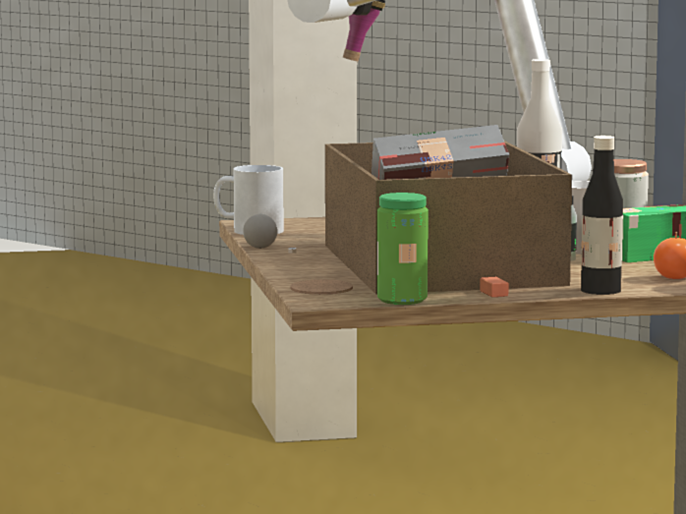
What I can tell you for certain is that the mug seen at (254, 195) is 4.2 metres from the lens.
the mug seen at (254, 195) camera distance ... 4.2 metres
